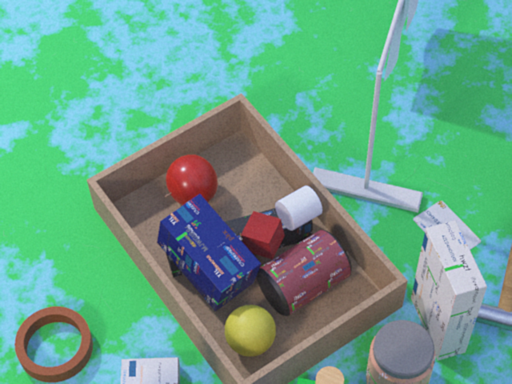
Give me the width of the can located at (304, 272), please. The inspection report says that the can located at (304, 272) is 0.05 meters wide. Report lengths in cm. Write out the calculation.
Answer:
True span = 5.0 cm (from the question)
There's nothing to calculate: the width is 5.0 cm.
